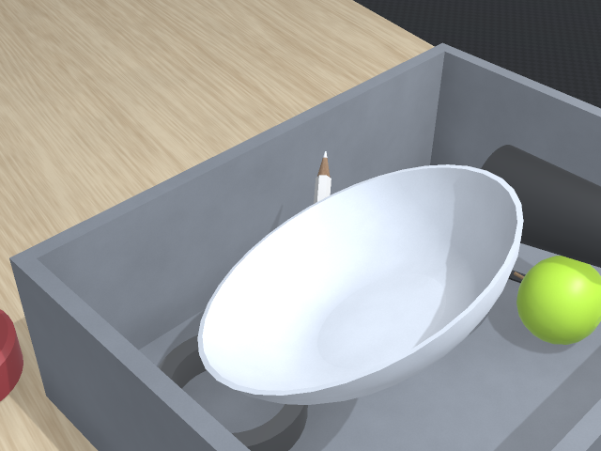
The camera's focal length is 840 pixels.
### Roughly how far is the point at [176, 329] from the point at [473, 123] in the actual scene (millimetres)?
Approx. 300 mm.

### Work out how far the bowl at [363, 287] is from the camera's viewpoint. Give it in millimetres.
Approx. 503 mm.

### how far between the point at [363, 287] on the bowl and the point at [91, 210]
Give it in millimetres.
Approx. 304 mm.

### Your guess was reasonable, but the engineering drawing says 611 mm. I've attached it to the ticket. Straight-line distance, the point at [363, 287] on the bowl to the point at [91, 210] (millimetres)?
611 mm.

